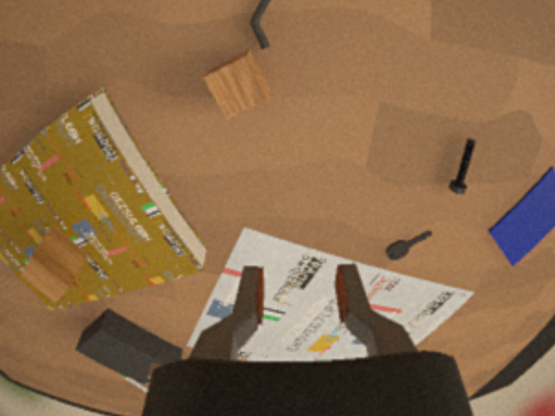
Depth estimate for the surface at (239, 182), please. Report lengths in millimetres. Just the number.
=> 219
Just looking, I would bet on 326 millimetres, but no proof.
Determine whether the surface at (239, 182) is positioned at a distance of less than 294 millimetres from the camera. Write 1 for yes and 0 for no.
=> 1
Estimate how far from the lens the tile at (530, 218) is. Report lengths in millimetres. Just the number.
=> 254
